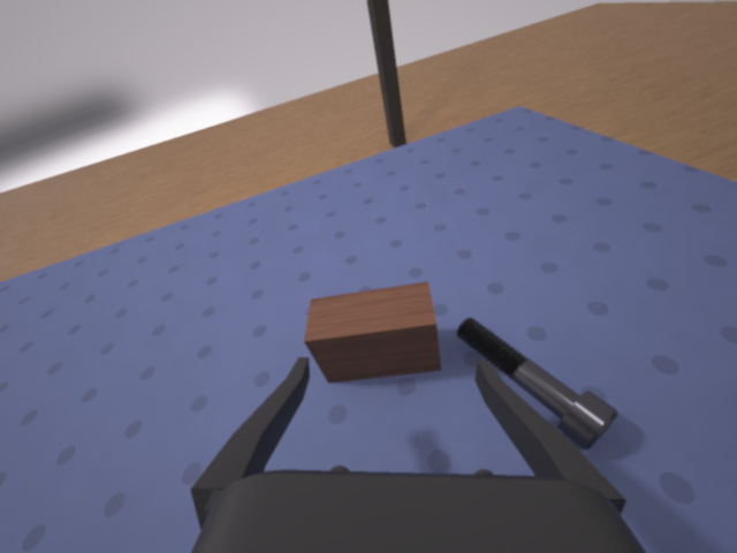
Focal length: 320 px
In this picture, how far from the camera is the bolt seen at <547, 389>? 16.3 centimetres
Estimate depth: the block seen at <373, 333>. 17.6 centimetres
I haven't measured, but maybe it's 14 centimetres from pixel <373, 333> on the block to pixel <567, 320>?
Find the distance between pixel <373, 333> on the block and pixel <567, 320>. 13.2 centimetres
